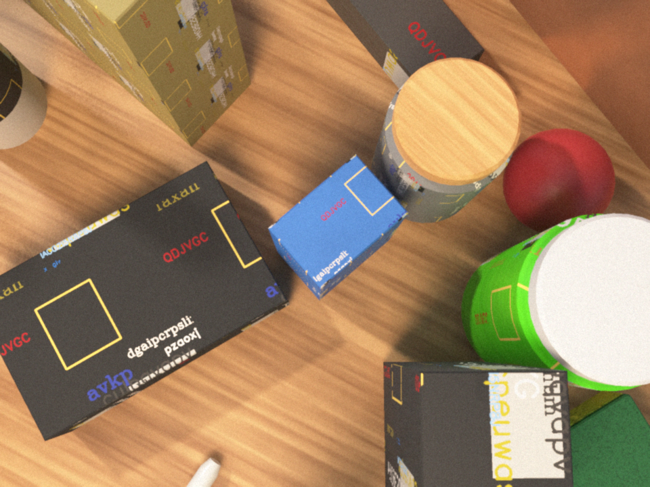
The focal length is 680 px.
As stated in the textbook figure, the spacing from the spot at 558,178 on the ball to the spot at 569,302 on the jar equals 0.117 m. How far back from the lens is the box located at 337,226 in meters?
0.353 m

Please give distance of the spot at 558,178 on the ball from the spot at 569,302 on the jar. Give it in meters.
0.117 m

